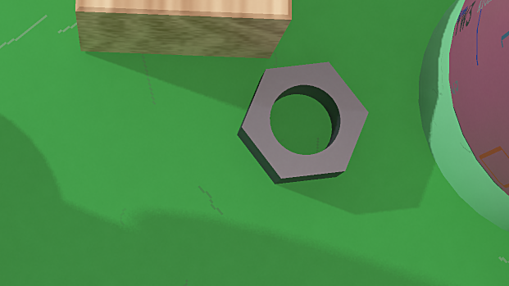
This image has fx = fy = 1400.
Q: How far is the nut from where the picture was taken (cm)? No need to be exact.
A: 41 centimeters
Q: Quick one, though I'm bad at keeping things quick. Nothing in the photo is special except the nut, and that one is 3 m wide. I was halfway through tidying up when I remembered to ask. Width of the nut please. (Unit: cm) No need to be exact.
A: I think there's been a mix-up: it looks like 3 centimeters, not 3 m.
